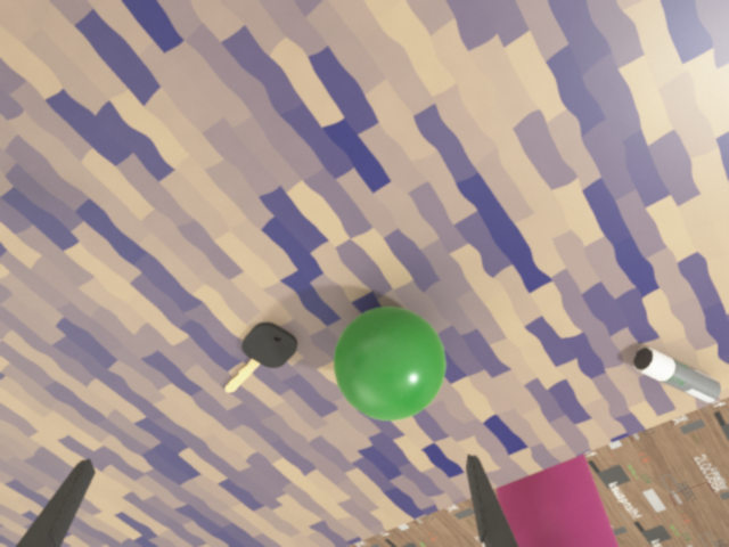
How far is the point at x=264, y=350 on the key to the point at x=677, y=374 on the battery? About 22.6cm.
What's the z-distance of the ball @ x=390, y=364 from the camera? About 25.3cm.
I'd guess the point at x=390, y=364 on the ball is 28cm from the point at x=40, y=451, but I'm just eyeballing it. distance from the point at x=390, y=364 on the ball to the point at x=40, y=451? About 26.8cm.
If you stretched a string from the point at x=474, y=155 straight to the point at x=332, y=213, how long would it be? About 7.2cm.
